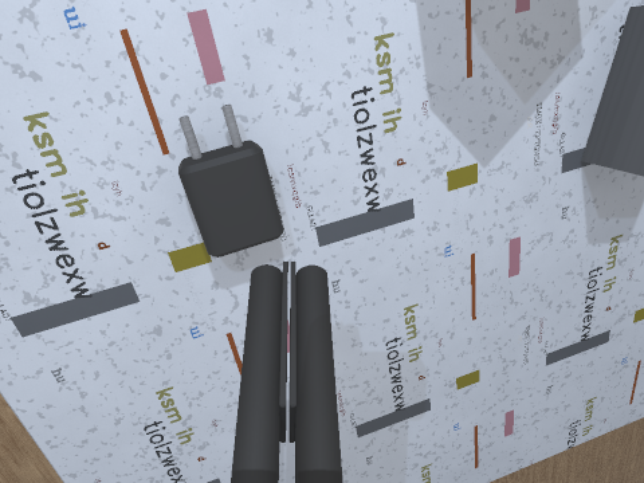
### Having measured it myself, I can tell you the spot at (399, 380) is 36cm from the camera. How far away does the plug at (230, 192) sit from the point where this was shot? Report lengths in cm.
22.3 centimetres.

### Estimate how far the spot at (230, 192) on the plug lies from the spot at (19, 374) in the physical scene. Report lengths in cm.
18.5 centimetres.

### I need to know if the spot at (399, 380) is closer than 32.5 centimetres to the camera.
Nope.

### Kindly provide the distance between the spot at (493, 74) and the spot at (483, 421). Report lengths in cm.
32.3 centimetres.

